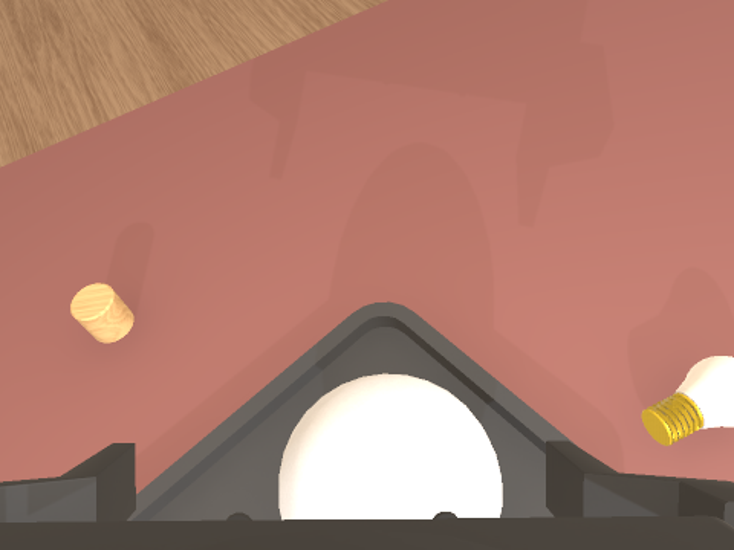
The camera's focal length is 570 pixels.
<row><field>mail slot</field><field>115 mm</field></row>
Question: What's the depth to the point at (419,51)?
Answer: 361 mm

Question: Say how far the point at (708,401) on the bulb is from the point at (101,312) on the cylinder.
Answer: 235 mm

